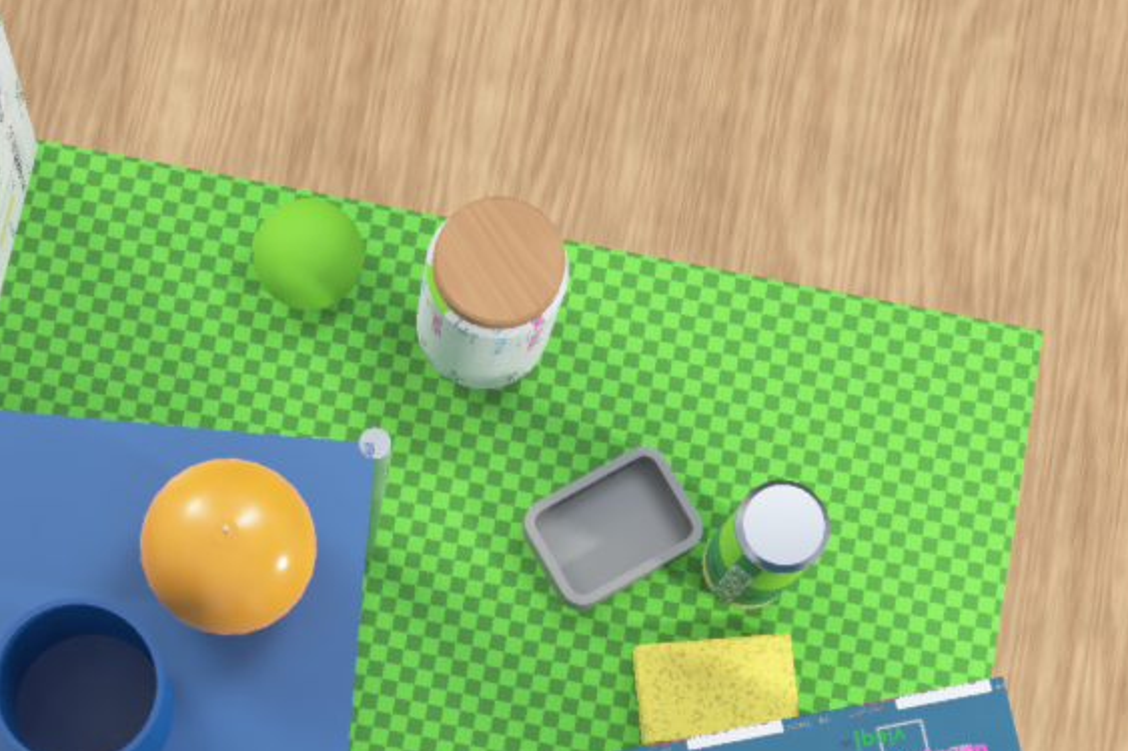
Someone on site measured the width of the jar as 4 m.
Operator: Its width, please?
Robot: 4 m can't be right. It looks like about 0.08 m.
